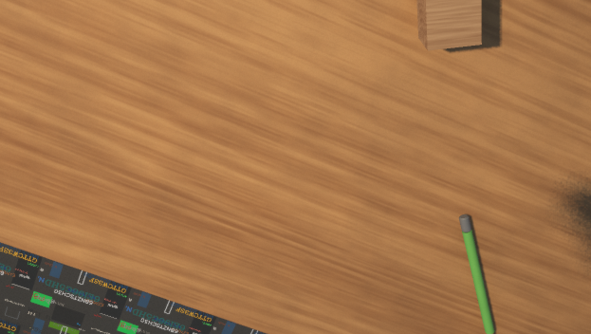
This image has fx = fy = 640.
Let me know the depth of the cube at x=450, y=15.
Maybe 14.3 inches.
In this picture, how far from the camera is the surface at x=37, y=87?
Its depth is about 16.3 inches.
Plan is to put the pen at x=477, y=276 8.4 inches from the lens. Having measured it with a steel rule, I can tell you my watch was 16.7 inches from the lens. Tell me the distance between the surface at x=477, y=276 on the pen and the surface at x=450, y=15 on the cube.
It's about 7.9 inches.
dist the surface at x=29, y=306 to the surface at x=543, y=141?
48 inches or so.
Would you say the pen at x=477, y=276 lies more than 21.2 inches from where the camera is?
No
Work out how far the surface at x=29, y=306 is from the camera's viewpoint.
Somewhere near 53.5 inches.
